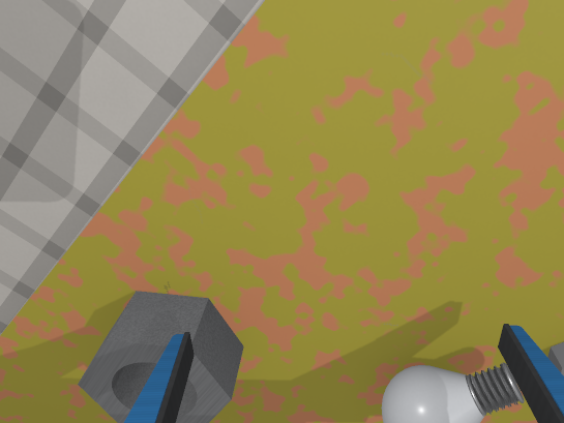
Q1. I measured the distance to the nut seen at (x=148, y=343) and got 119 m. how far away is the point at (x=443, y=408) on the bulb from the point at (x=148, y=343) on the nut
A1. 83 mm

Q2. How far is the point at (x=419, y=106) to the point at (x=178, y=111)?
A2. 57 mm

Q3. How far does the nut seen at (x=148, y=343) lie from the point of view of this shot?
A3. It looks closer to 119 mm, so I'd double-check that 119 m.

